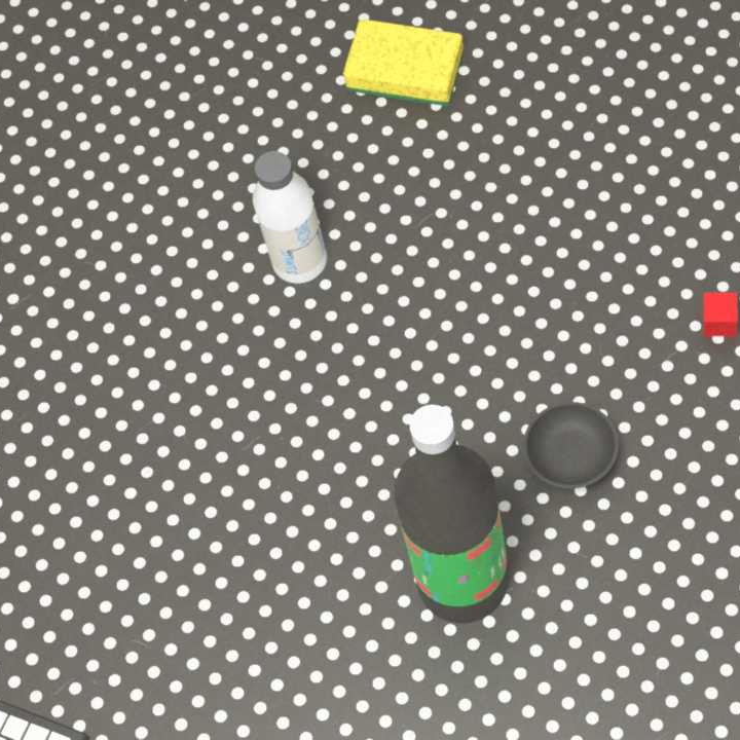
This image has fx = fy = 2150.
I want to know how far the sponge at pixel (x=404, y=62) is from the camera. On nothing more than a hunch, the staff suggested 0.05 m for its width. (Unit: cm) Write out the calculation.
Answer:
Actual size ~ 6.8 cm
Opposite edges: (398, 97), (408, 27)
Apparent size = sqrt((408 - 398)**2 + (97 - 27)**2) = 71 px
Depth = focal length * actual size / apparent size = 2150 * 6.8 / 71 = 205.9 cm
